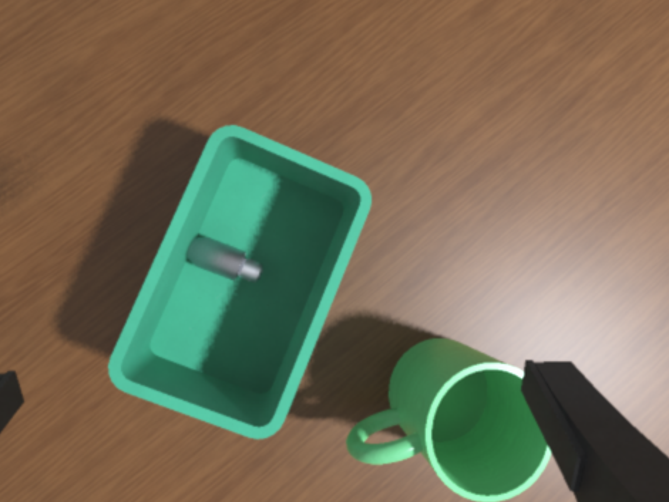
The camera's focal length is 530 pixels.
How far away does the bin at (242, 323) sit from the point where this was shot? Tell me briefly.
Somewhere near 13.3 inches.
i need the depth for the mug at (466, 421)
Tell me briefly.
It's about 13.9 inches away.
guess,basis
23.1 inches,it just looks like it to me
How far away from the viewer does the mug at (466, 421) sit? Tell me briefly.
The depth is 13.9 inches.
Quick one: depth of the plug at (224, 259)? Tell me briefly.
12.5 inches or so.
